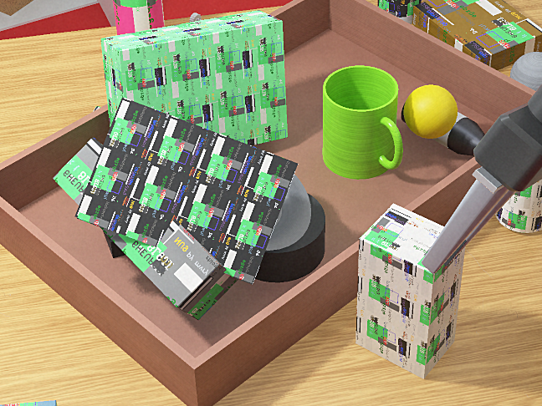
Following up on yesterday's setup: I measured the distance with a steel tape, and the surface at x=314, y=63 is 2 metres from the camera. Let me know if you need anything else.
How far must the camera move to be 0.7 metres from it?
Going by the figure you gave, it's 1.3 metres.
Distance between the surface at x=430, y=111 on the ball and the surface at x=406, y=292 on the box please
I get 0.4 metres.
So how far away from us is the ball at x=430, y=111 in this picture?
The depth is 1.7 metres.
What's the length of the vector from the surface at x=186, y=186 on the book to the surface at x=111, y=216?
I get 0.1 metres.
